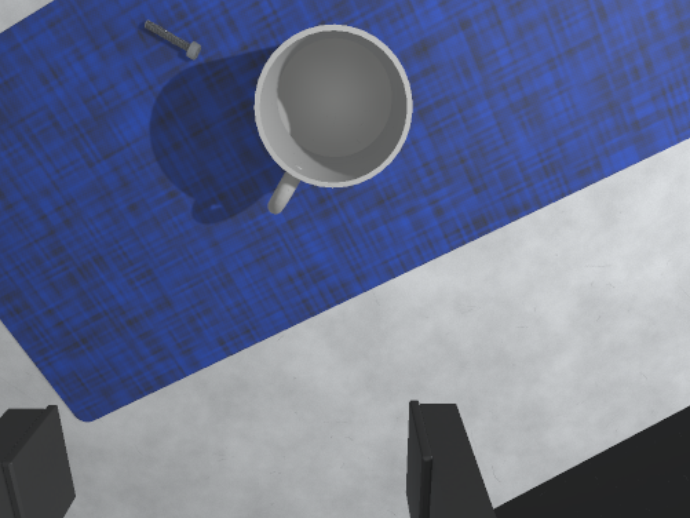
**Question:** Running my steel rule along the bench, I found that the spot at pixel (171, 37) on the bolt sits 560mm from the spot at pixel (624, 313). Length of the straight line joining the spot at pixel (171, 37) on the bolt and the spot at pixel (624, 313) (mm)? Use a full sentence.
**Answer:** In the real scene, the spot at pixel (171, 37) on the bolt and the spot at pixel (624, 313) are separated by 560mm, point to point.

